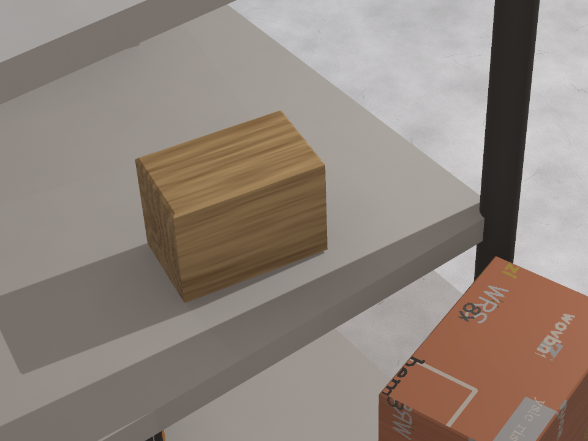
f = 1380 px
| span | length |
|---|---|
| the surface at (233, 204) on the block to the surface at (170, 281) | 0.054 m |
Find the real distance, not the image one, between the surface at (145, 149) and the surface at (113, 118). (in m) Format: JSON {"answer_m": 0.029}
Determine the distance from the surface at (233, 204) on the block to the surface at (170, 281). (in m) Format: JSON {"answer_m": 0.054}
